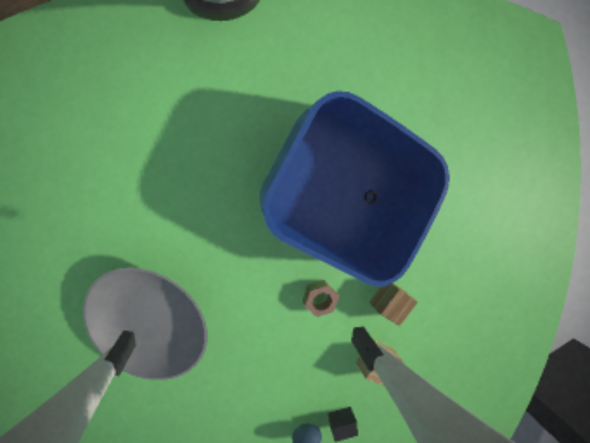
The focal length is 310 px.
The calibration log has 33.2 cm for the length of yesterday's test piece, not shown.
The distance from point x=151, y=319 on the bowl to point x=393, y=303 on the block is 26 cm.
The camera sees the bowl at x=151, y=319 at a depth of 30.4 cm.
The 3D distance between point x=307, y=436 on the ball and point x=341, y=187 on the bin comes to 31.2 cm.
